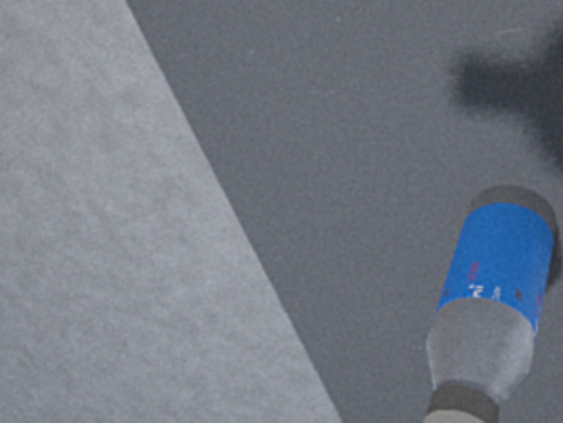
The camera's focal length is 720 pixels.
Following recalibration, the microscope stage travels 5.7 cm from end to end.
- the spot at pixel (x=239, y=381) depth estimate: 207.3 cm.
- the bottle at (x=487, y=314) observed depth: 30.6 cm.
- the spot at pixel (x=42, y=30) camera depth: 148.3 cm.
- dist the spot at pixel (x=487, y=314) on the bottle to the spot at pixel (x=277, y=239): 18.6 cm.
